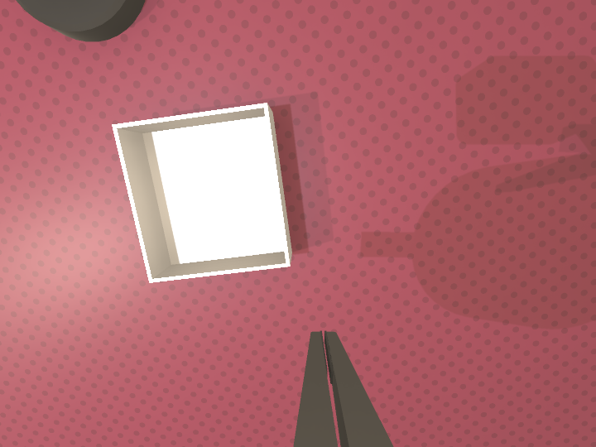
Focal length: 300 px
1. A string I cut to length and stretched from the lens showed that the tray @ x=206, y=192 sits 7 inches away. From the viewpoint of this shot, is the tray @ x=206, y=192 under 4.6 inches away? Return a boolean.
False
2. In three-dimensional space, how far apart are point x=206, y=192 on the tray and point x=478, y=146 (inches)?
6.4 inches
